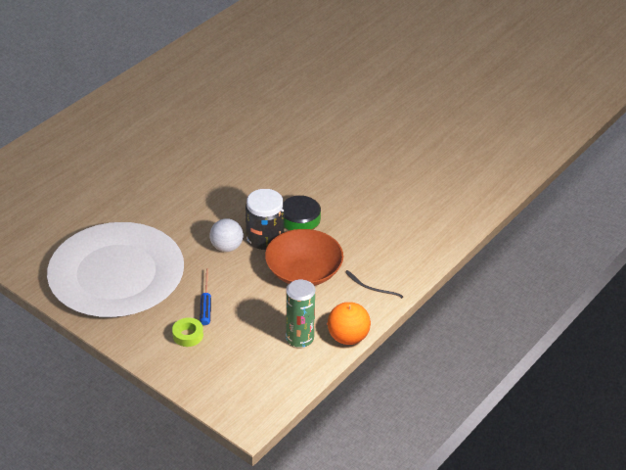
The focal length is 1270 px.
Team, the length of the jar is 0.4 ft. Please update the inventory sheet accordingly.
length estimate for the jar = 0.4 ft
